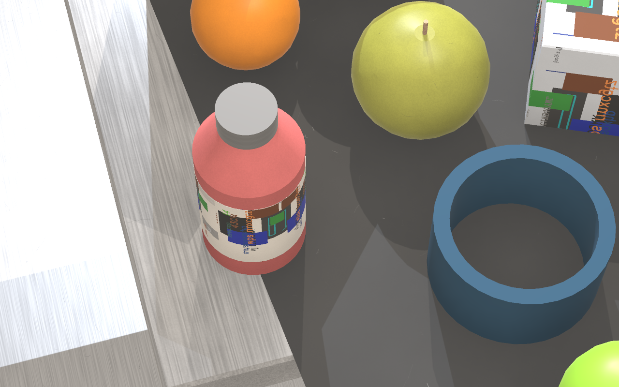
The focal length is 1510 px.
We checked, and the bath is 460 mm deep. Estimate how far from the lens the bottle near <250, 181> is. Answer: 729 mm
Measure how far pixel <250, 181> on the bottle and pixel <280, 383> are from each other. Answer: 880 mm
